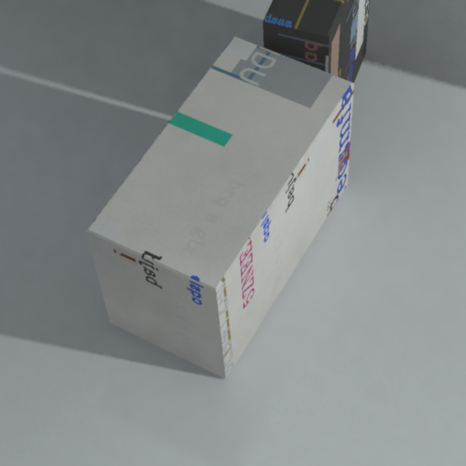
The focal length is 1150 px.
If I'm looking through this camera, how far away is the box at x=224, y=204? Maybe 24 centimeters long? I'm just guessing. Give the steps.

Real size ≈ 14.2 cm
Edges: (136, 335), (305, 64)
Size in the image = √((305 - 136)² + (335 - 64)²) = 319 px
Distance = focal length × real size / size in the image = 1150 × 14.2 / 319 = 51.2 cm
